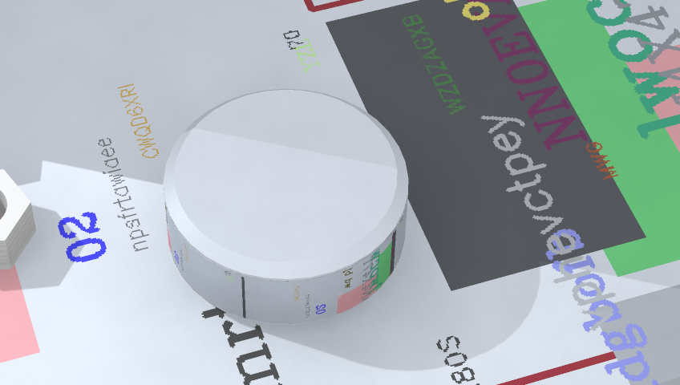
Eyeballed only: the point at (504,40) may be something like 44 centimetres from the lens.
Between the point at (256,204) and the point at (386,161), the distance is 4.9 centimetres.
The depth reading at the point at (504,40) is 72 centimetres.
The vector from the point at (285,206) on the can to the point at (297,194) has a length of 0.6 centimetres.
